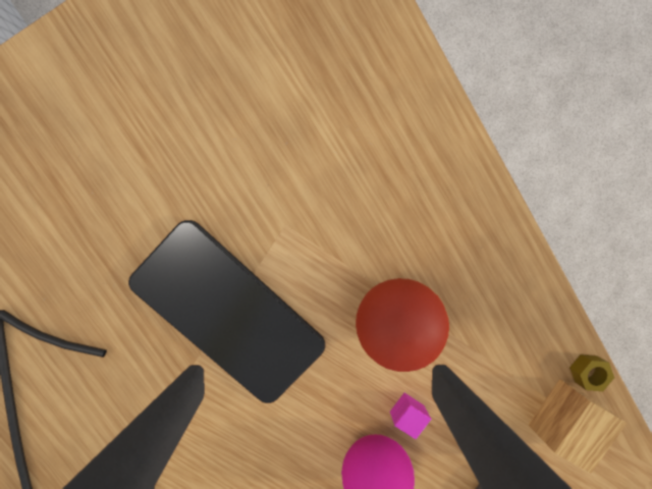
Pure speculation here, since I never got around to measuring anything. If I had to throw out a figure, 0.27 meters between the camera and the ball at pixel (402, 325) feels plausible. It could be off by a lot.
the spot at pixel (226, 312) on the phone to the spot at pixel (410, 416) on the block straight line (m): 0.167
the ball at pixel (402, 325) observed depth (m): 0.24
